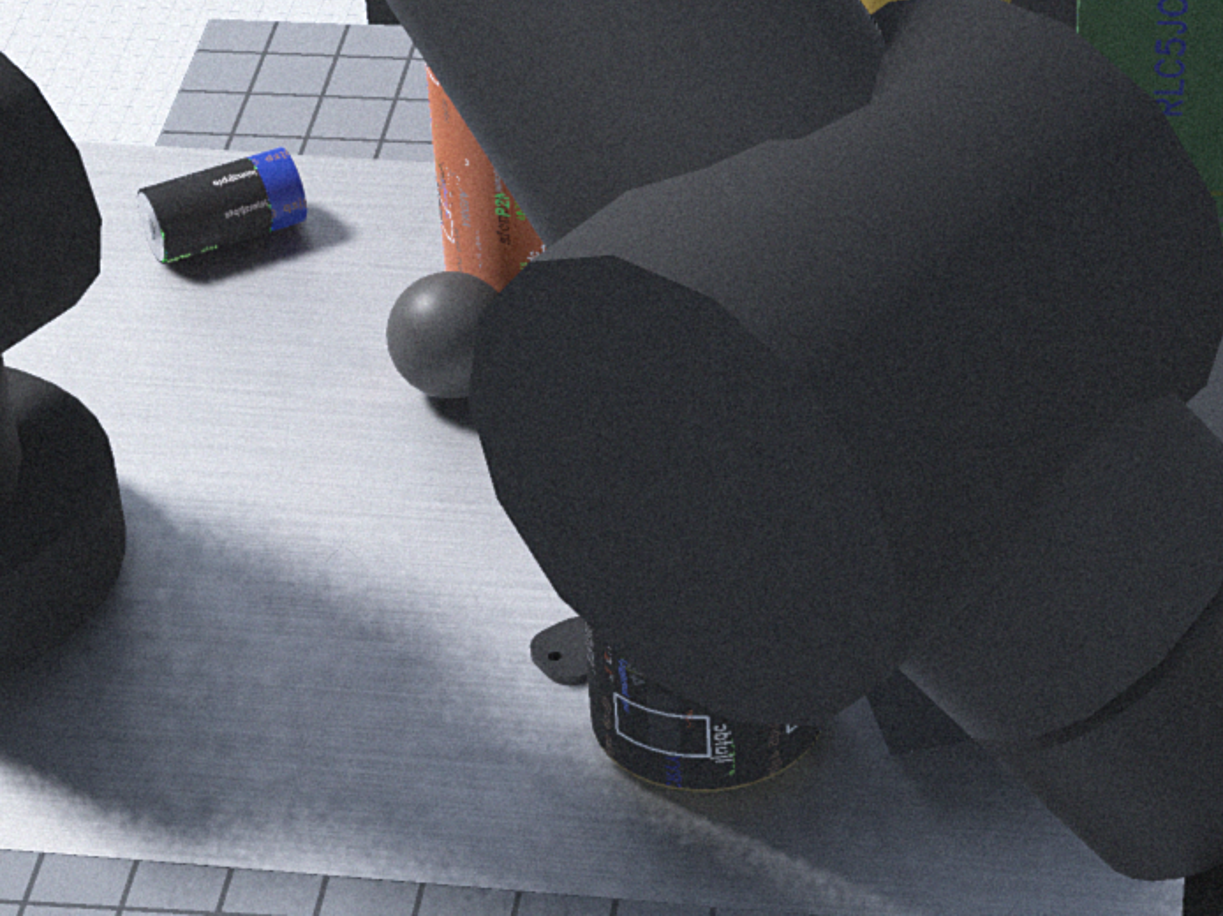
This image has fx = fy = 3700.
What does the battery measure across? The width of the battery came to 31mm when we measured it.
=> 31mm.
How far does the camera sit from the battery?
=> Approx. 1479mm.
